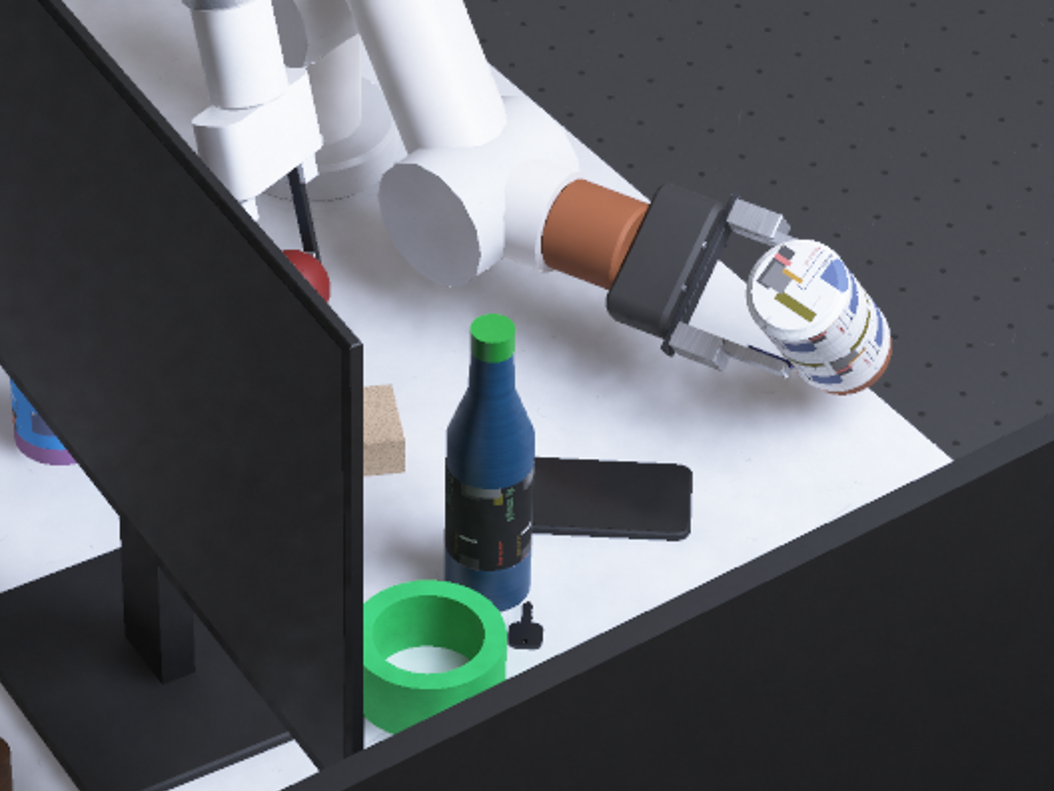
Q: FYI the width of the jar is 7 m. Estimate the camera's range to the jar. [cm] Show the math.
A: 7 m can't be right, so I'll go by the picture.
Physical size ≈ 7.0 cm
Endpoints: (781, 350), (859, 285)
Apparent size = √((859 − 781)² + (350 − 285)²) = 102 px
Focal length ≈ 4750 px
Distance from the camera = focal length × physical size / apparent size = 4750 × 7.0 / 102 = 326.0 cm
